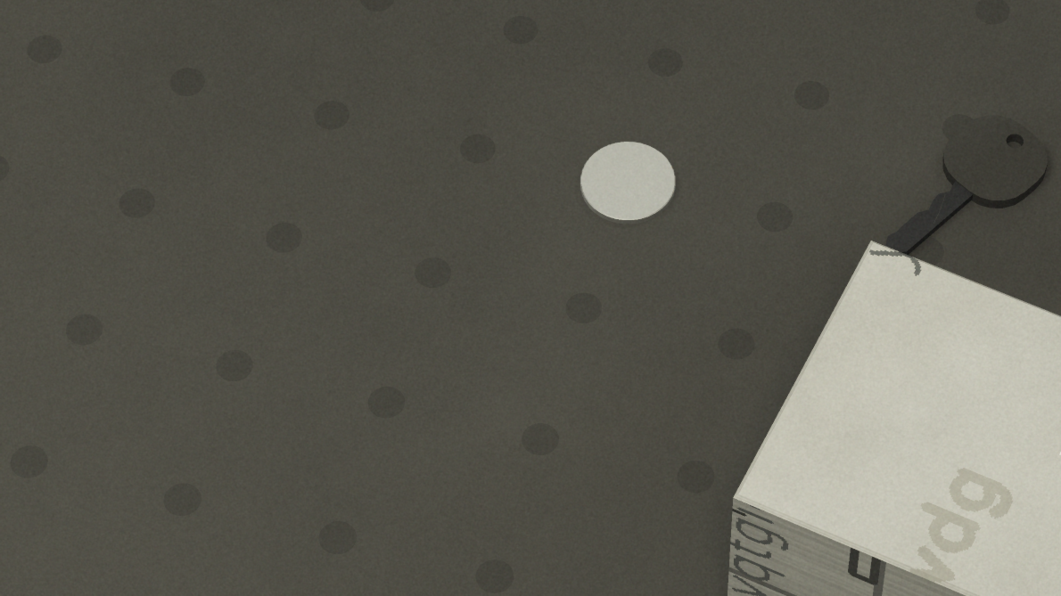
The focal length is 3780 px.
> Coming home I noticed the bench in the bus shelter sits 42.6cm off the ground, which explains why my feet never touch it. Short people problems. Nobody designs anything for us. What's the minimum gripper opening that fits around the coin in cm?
2.2cm
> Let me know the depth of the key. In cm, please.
86.3cm
